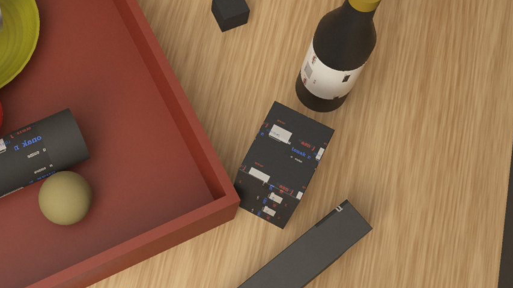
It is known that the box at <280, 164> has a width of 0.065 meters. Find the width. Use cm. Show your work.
Actual span = 6.5 cm (your figure)
There's nothing to calculate: the width is 6.5 cm.
